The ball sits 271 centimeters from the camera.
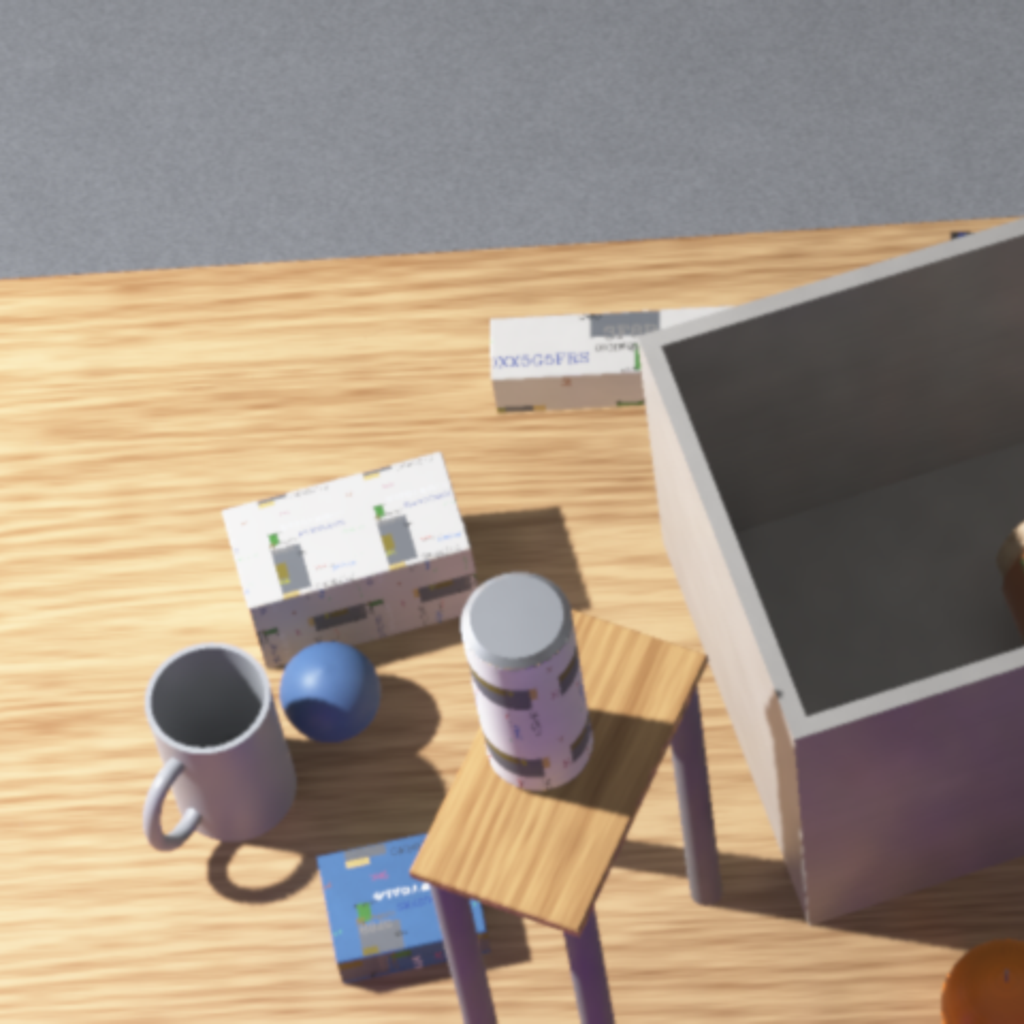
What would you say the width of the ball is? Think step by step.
Distance ≈ 271.0 cm, as given
Endpoints: (280, 692), (380, 692)
Size in the image = 380 - 280 = 100 px
Focal length ≈ 4510 px
Real size = distance * size in the image / focal length = 271.0 * 100 / 4510 = 6.0 cm
